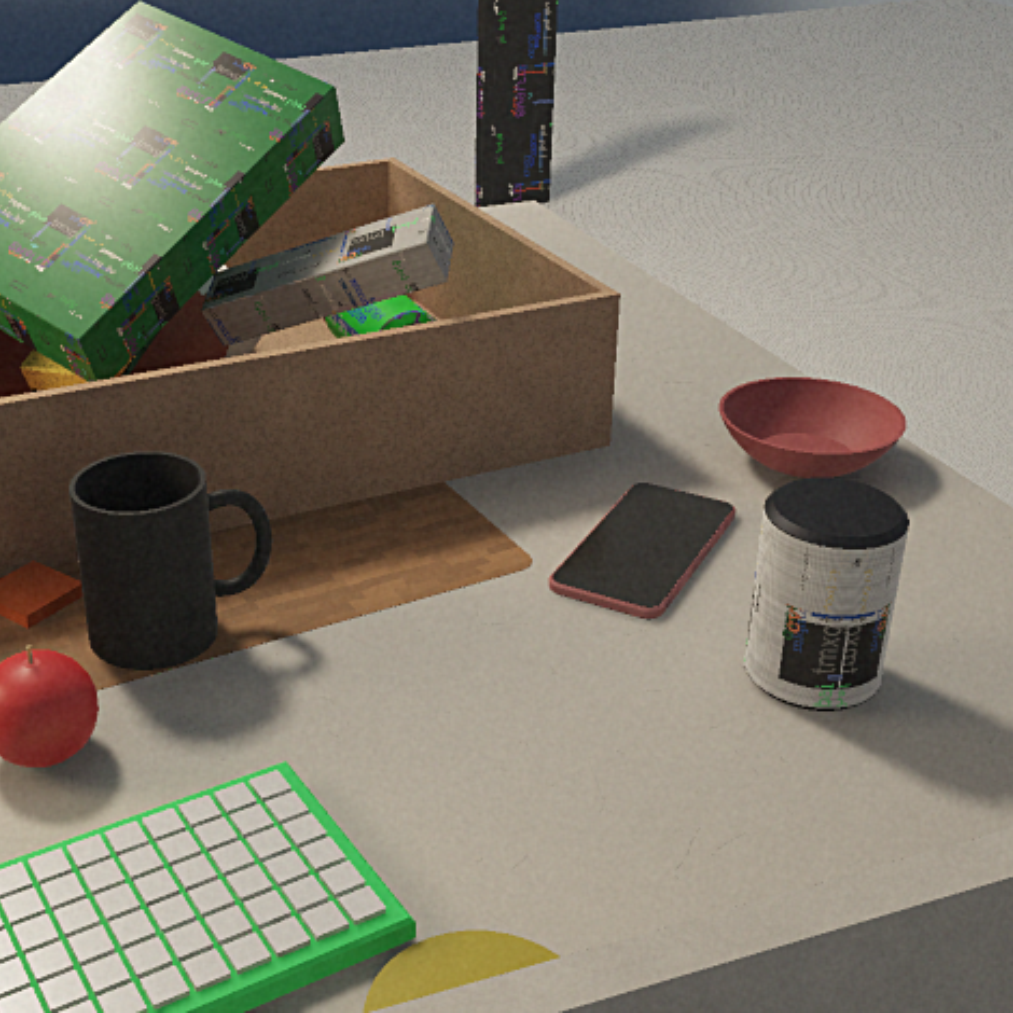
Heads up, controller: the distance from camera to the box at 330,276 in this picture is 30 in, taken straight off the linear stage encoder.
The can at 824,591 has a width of 2.1 in.
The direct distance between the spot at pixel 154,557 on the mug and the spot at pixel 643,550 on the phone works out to 9.5 in.
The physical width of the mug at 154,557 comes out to 3.3 in.
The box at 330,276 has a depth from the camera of 30 in.
